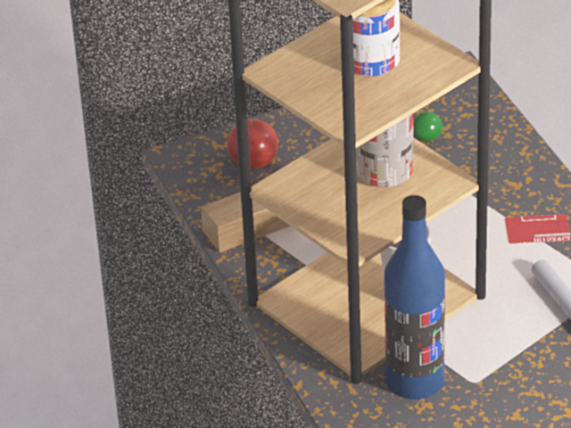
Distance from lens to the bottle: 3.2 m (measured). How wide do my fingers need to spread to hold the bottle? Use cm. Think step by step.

Depth = 320.0 cm (from the question)
Endpoints: (384, 296), (444, 296)
Apparent span = 444 − 384 = 60 px
Focal length ≈ 2550 px
Actual span = depth × apparent span / focal length = 320.0 × 60 / 2550 = 7.5 cm
